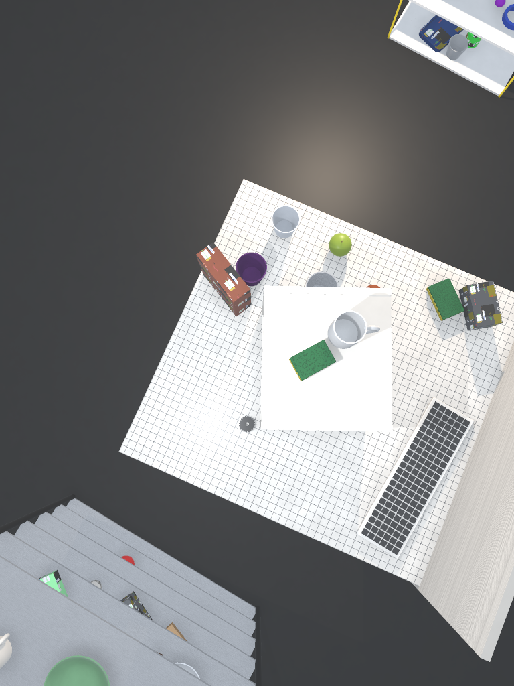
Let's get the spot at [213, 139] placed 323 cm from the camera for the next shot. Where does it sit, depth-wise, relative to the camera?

Around 256 cm

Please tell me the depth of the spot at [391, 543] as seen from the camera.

Around 155 cm

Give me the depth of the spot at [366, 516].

Around 157 cm

